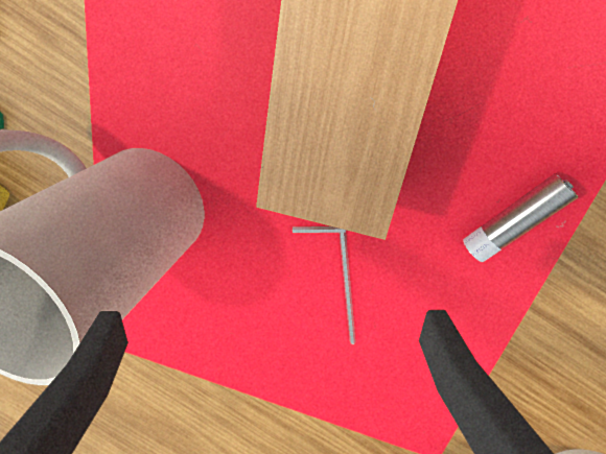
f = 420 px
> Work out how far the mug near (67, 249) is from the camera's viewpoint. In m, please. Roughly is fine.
0.15
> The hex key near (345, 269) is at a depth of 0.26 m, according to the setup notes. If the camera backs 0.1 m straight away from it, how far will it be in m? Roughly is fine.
0.36
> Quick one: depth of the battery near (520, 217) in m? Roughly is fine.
0.21
